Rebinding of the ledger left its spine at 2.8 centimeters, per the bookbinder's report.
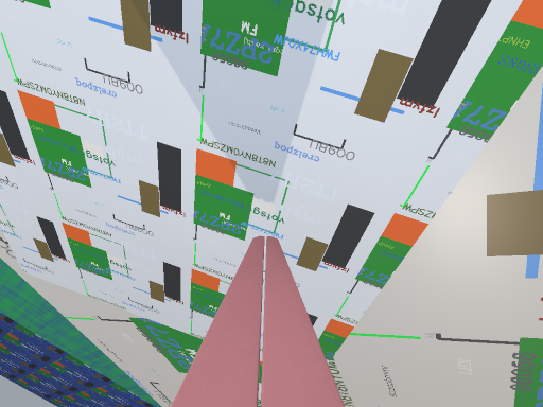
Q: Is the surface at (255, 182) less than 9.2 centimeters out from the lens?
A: Nope
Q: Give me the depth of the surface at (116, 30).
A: 10.6 centimeters
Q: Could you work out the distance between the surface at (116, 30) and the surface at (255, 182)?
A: 6.6 centimeters
